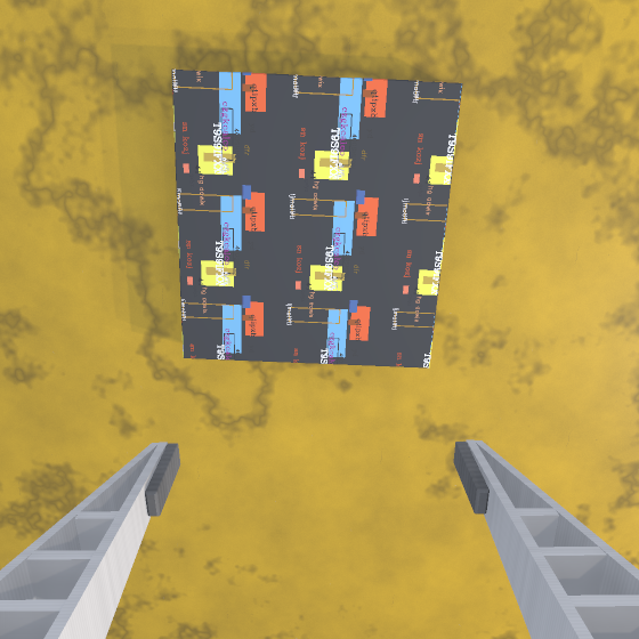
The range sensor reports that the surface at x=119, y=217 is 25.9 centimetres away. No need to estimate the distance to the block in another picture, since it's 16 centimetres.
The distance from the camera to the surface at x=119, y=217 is 25.9 centimetres.
